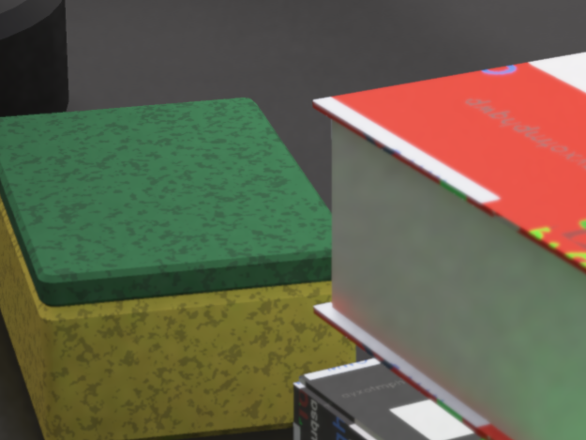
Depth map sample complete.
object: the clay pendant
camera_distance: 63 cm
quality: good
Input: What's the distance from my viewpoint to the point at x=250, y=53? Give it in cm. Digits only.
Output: 69.3
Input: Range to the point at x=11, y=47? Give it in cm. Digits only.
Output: 60.6
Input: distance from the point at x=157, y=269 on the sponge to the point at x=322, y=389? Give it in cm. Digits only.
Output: 6.2
